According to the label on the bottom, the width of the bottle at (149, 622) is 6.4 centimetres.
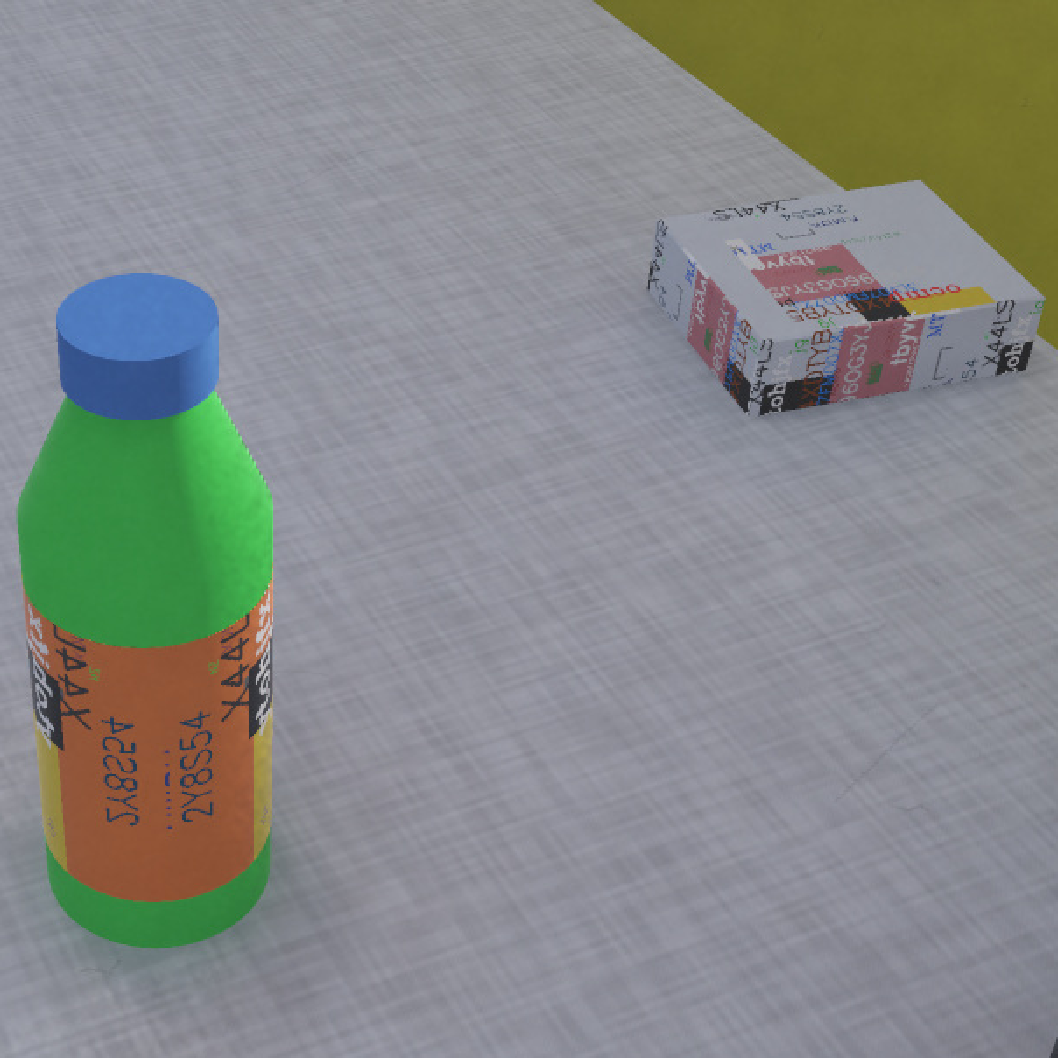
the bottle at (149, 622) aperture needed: 6.4 centimetres
